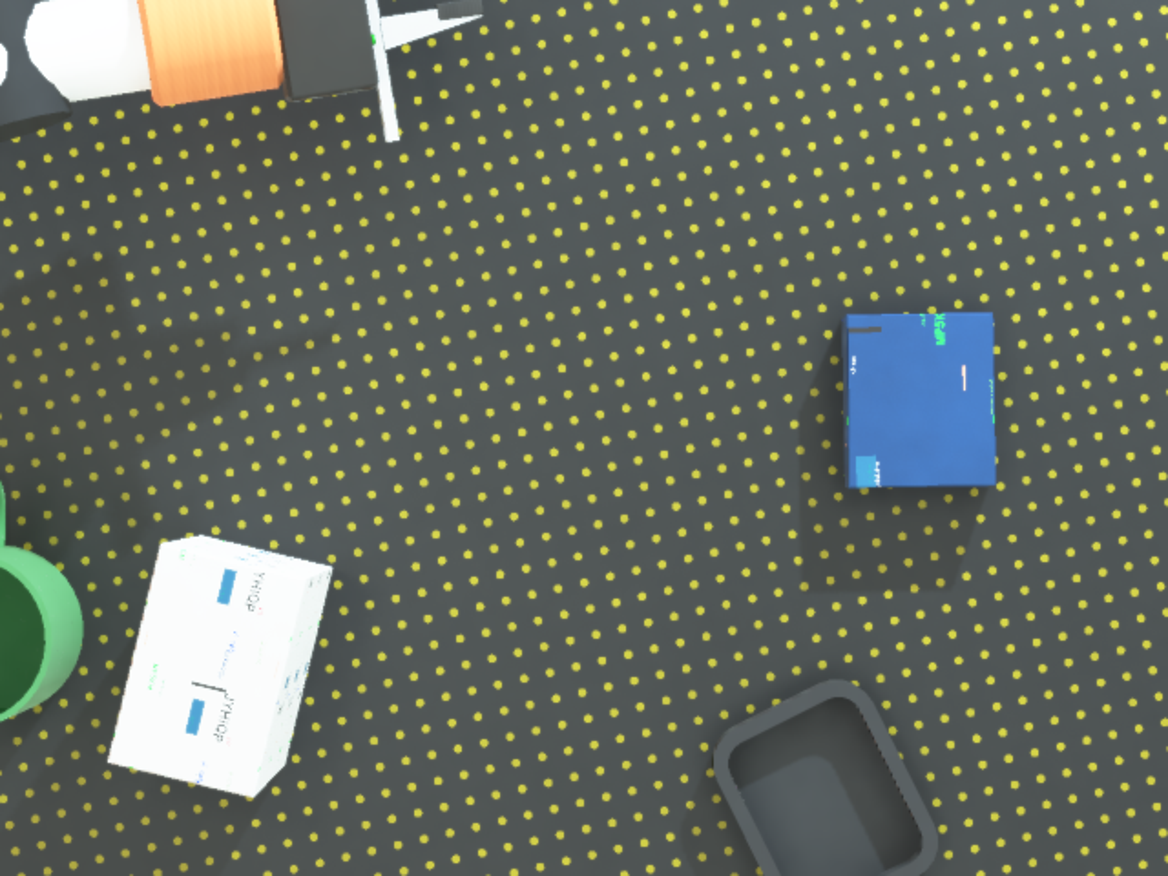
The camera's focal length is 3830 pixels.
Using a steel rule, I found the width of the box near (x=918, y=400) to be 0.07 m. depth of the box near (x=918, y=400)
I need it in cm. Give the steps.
Physical span ~ 7.0 cm (from the question)
Opposite edges: (843, 401), (993, 399)
Apparent span = sqrt((993 - 843)**2 + (401 - 399)**2) = 150 px
Depth = focal length * physical span / apparent span = 3830 * 7.0 / 150 = 178.7 cm
